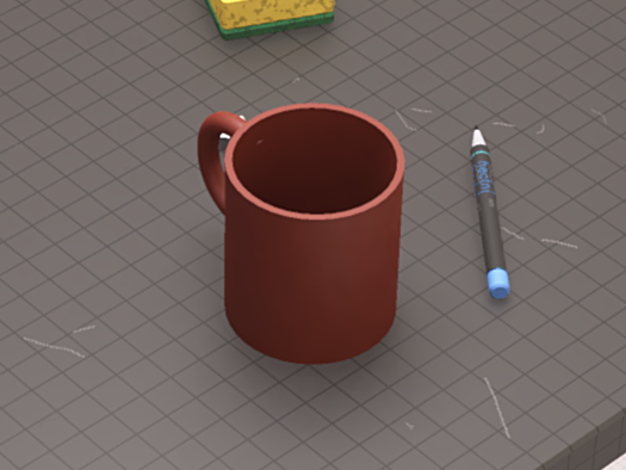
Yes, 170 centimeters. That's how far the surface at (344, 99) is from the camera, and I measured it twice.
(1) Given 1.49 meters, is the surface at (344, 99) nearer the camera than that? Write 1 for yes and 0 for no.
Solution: 0
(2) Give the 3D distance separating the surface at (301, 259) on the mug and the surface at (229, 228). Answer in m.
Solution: approximately 0.05 meters
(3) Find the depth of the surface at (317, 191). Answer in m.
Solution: approximately 1.57 meters
